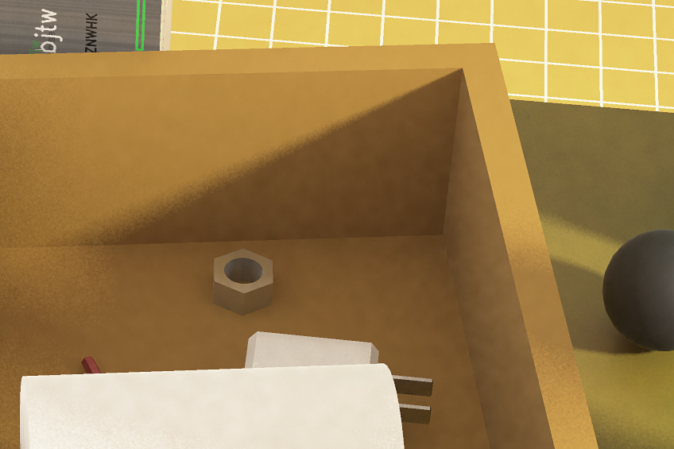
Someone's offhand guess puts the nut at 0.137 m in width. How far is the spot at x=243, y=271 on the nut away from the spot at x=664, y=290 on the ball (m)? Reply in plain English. approx 0.14 m
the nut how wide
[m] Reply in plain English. 0.02 m or so.
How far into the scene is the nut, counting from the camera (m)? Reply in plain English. Roughly 1.131 m from the viewpoint.
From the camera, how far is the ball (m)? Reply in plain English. That's 1.097 m.
